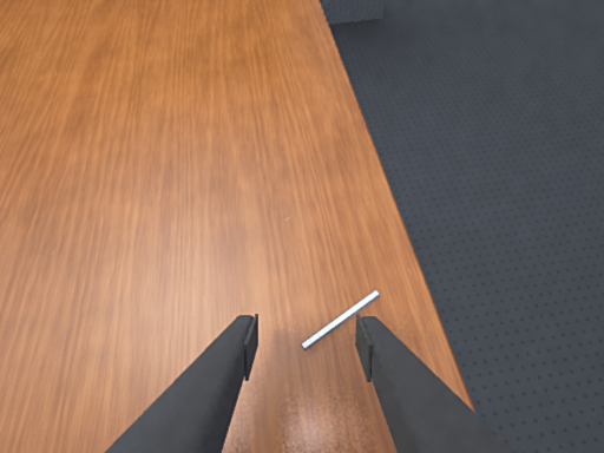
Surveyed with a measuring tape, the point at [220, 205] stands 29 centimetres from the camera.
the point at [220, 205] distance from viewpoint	29 centimetres
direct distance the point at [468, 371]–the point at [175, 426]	103.9 centimetres
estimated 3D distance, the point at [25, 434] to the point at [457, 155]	143.5 centimetres
